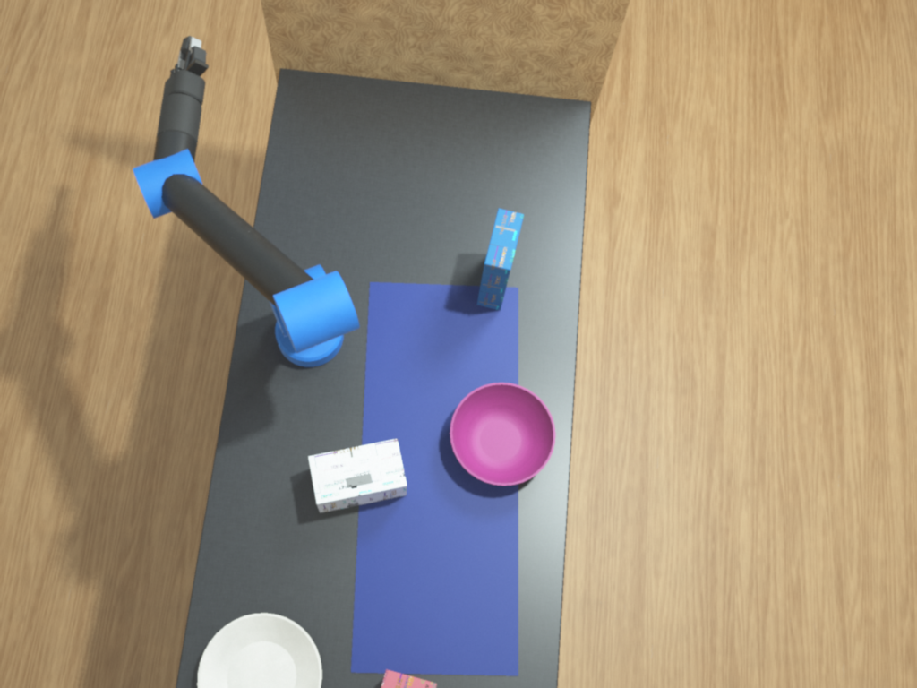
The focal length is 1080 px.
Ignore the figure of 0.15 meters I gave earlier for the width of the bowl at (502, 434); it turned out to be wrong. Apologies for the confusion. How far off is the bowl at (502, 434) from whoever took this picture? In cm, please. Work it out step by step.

Real span ≈ 15.1 cm
Edges: (450, 434), (554, 434)
Span in pixels = 554 - 450 = 104 px
Depth = focal length × real span / span in pixels = 1080 × 15.1 / 104 = 156.8 cm
